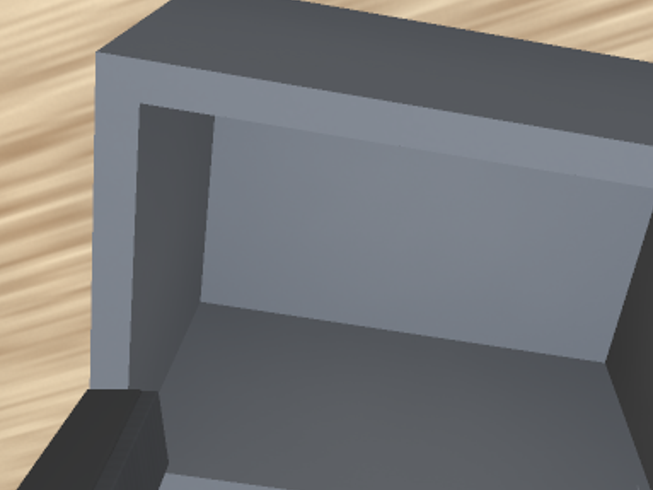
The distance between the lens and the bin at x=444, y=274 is 20 centimeters.
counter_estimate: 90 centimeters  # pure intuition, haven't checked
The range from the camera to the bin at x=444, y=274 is 20 centimeters.
